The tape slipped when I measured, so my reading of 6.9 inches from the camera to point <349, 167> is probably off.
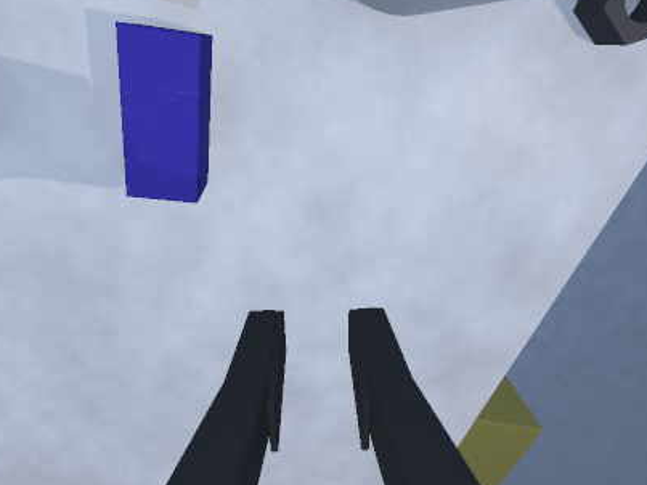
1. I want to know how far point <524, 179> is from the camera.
about 9.1 inches
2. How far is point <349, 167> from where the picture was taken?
about 8.5 inches
